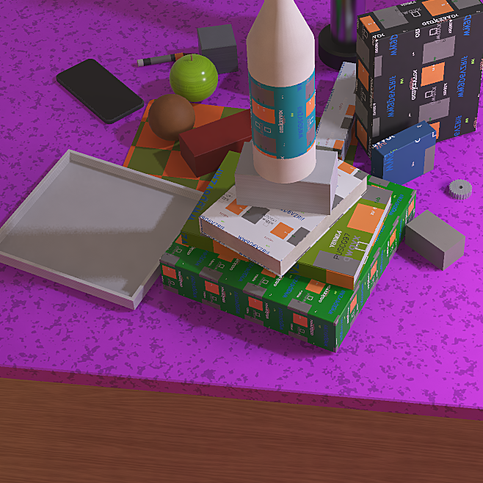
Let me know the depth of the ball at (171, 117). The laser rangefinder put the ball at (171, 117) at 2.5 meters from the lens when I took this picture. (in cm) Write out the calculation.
Depth = 250.0 cm (from the question)
No estimate is needed, so the answer is 250.0 cm.
